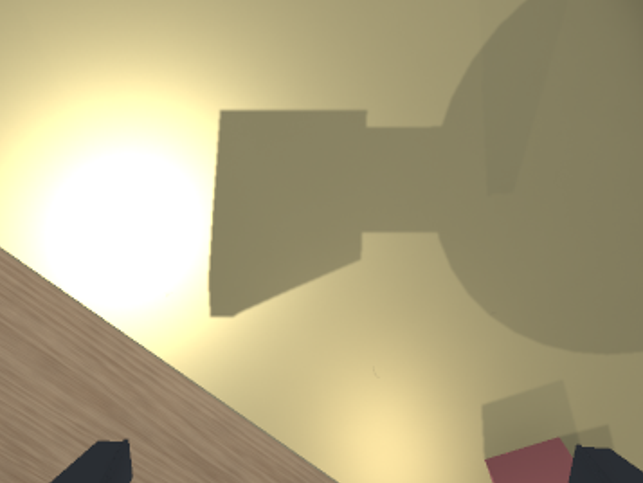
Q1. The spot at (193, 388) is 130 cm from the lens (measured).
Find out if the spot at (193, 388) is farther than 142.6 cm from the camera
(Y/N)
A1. N

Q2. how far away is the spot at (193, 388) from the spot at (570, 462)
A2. 117.5 cm

